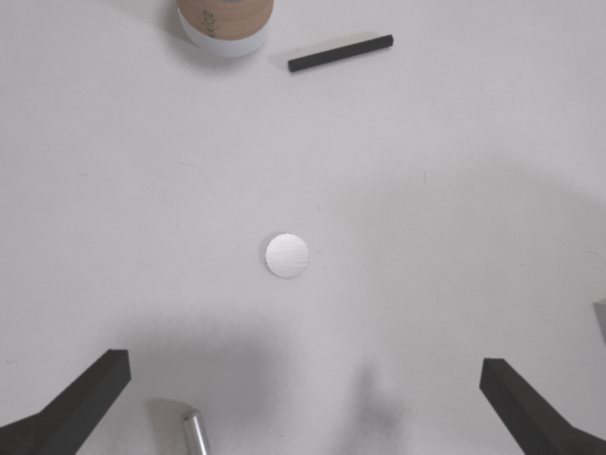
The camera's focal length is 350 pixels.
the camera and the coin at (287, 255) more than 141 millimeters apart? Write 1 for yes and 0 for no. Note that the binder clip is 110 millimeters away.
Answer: 1
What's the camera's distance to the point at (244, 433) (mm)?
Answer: 176 millimeters
